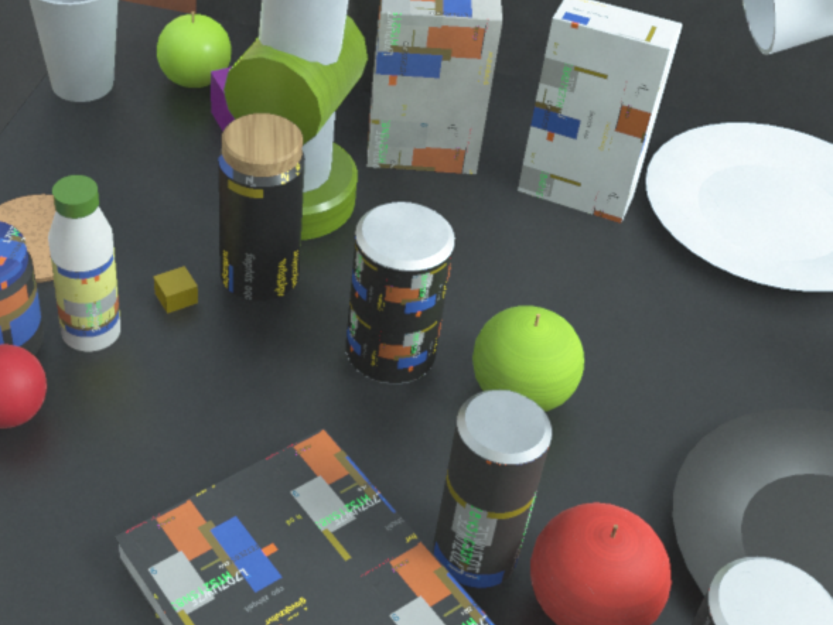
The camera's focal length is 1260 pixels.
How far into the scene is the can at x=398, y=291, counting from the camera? 83.3 centimetres.
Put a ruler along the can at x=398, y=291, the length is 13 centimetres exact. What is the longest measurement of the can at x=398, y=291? 13 centimetres.
